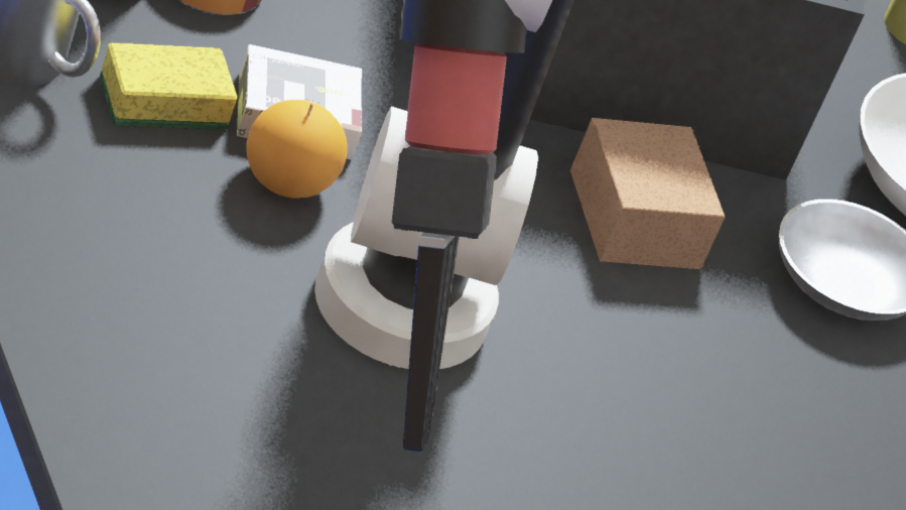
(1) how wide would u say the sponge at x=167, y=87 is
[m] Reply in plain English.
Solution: The sponge at x=167, y=87 measures 0.06 metres across.
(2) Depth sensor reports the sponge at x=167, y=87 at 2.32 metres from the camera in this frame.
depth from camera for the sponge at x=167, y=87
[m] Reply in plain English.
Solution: Along the camera's viewing axis, the sponge at x=167, y=87 is 2.32 metres out.
